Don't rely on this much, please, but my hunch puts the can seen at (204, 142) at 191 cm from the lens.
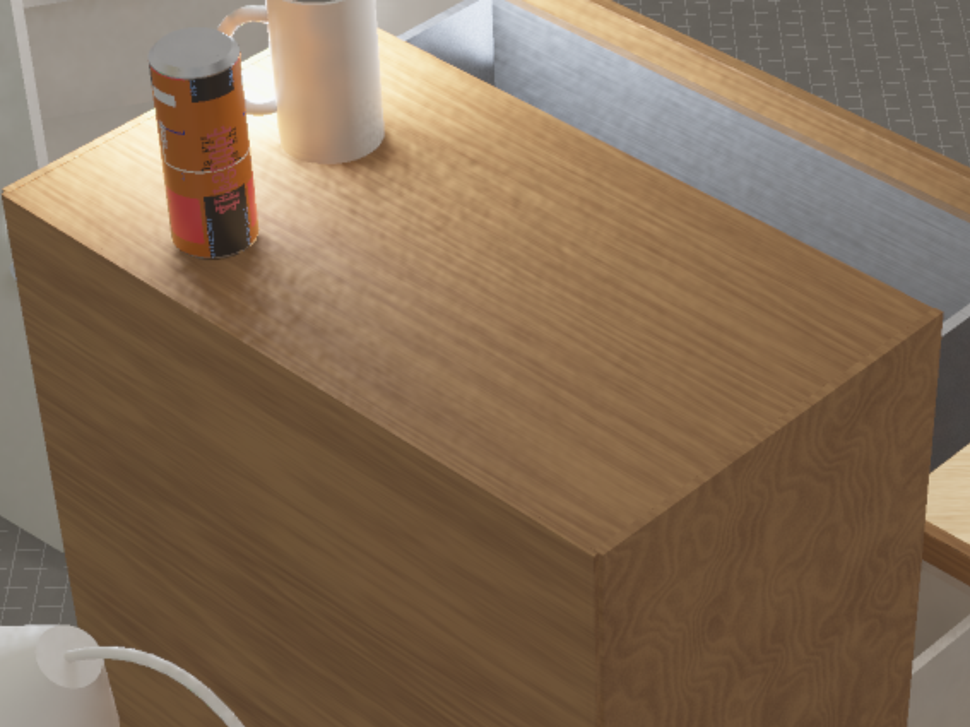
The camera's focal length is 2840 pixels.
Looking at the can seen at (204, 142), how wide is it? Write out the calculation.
Depth ≈ 166.0 cm
Endpoints: (159, 149), (249, 137)
Size in the image = √((249 - 159)² + (149 - 137)²) = 91 px
Real size = depth · size in the image / focal length = 166.0 · 91 / 2840 = 5.3 cm
